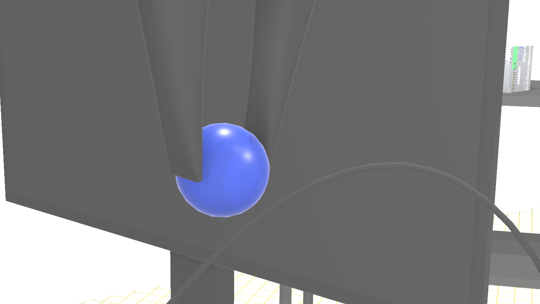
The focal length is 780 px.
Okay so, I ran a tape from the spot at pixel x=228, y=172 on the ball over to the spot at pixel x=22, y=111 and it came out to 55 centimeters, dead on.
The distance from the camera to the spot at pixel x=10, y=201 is 84.5 centimeters.
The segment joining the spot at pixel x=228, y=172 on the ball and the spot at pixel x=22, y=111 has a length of 55 centimeters.
